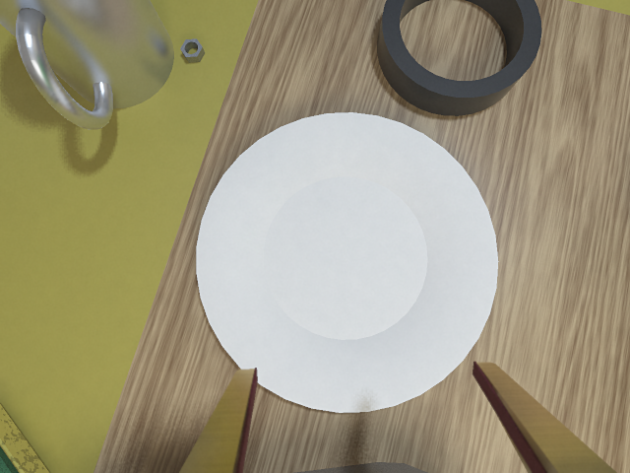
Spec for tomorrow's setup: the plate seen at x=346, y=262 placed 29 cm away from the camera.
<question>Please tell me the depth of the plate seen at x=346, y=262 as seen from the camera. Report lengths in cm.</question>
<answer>25.4 cm.</answer>
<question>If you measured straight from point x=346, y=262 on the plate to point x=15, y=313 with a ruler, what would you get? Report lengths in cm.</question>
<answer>20.5 cm.</answer>
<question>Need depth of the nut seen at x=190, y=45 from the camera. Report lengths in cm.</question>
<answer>28.2 cm.</answer>
